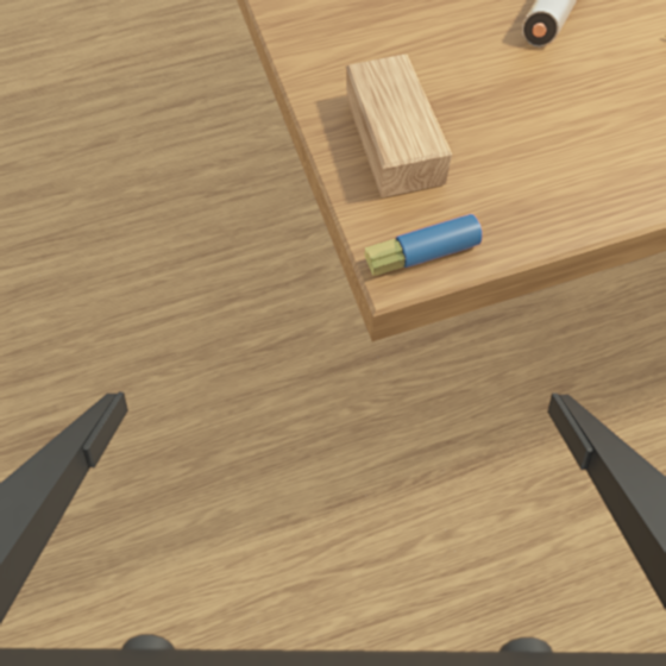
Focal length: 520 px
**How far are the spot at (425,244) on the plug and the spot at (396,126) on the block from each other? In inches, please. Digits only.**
2.5

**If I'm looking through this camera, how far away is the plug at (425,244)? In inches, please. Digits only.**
9.1

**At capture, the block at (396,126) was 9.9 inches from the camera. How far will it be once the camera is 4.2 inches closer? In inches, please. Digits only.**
5.7

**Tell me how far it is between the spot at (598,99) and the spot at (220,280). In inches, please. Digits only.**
35.7

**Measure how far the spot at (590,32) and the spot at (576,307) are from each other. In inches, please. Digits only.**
31.9

